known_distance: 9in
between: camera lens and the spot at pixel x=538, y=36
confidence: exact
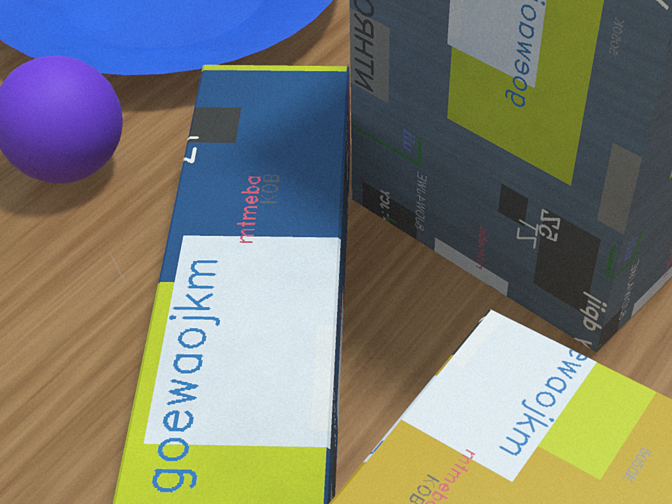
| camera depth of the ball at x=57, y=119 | 12in |
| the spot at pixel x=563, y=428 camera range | 7in |
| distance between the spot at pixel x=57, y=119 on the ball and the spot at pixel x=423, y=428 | 6in |
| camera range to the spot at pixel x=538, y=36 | 9in |
